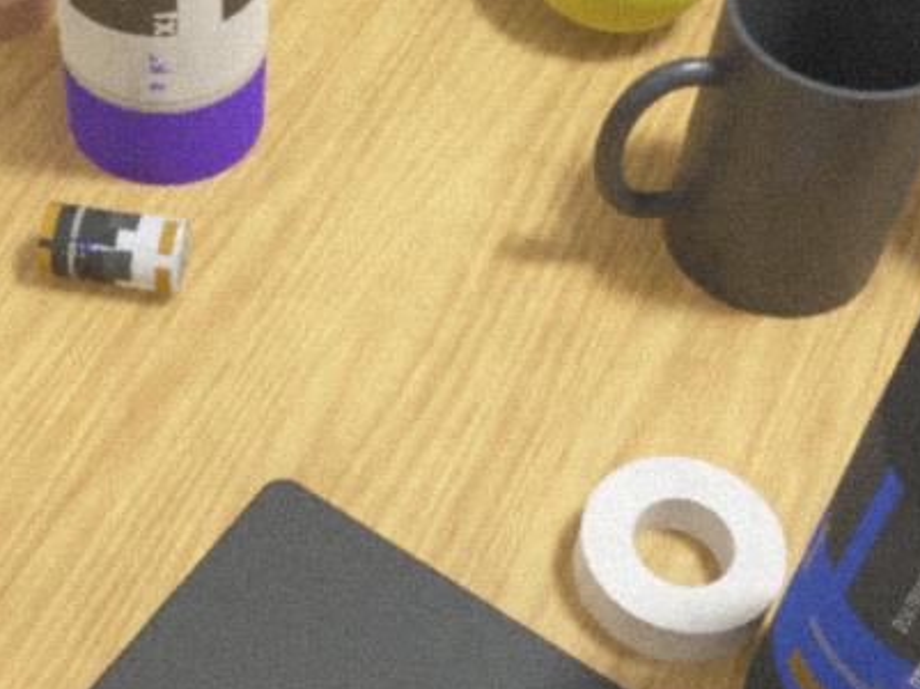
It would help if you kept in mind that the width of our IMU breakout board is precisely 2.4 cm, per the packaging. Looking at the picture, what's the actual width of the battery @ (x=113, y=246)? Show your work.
Distance ≈ 63.8 cm
Edge pixels: (109, 281), (119, 213)
Span in the image = sqrt((119 - 109)^2 + (281 - 213)^2) = 69 px
Focal length ≈ 1830 px
Actual span = distance * span in the image / focal length = 63.8 * 69 / 1830 = 2.4 cm
